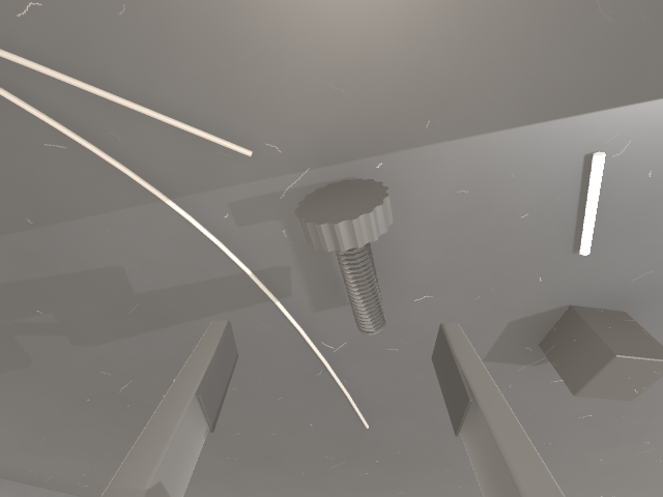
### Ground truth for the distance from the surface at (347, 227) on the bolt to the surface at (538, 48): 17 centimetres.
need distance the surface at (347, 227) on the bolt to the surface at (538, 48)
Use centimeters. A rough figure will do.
17 centimetres

